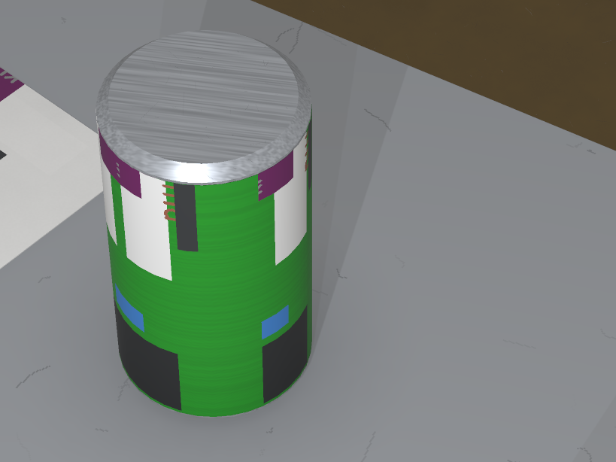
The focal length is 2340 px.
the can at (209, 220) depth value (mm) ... 704
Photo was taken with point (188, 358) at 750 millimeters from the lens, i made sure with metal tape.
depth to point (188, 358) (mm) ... 750
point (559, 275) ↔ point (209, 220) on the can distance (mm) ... 169
